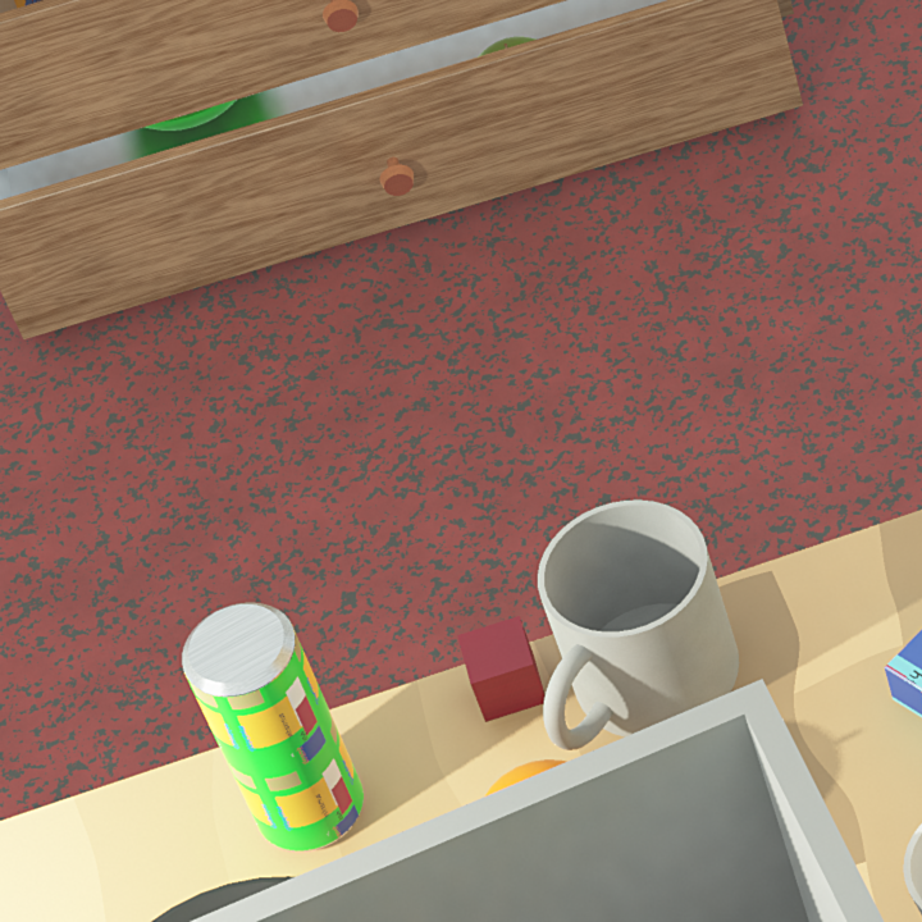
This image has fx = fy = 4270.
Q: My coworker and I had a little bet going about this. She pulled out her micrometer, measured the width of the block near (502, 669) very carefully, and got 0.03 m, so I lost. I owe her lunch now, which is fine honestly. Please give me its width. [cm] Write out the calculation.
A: True size = 3.0 cm (given)
Answer: 3.0 cm
